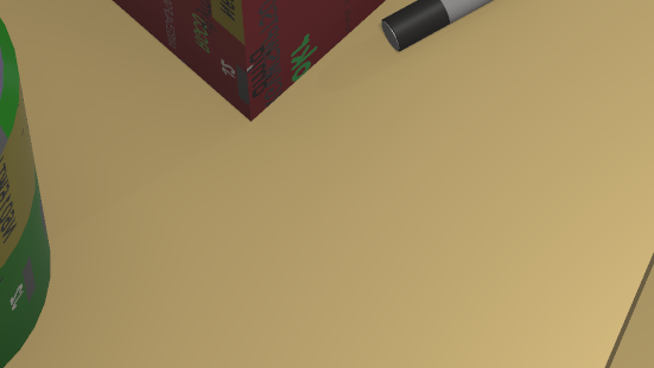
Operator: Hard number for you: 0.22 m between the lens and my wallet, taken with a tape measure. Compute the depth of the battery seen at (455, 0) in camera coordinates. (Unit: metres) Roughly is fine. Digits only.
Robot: 1.3
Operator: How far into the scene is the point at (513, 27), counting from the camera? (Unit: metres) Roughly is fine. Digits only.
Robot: 1.3
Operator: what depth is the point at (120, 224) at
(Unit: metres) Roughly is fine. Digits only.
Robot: 1.3
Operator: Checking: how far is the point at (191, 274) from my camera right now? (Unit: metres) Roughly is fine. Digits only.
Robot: 1.3
